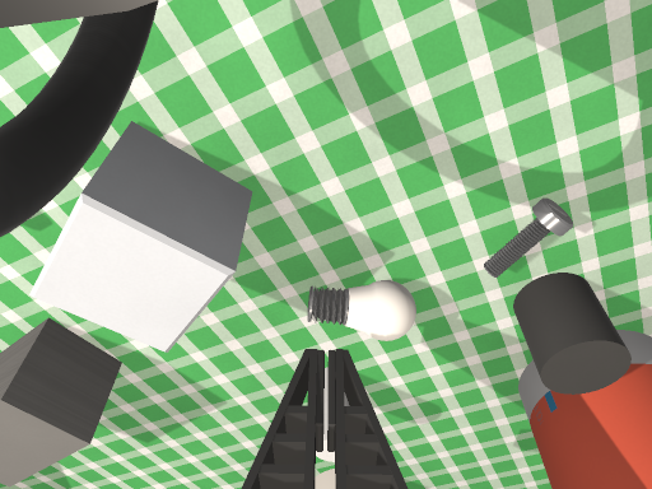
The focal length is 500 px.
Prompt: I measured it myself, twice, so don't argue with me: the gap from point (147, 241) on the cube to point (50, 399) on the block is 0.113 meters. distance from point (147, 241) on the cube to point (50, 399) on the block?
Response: 0.113 meters.

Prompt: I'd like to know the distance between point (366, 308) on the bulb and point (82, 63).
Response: Roughly 0.13 meters.

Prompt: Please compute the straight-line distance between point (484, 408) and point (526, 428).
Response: Roughly 0.033 meters.

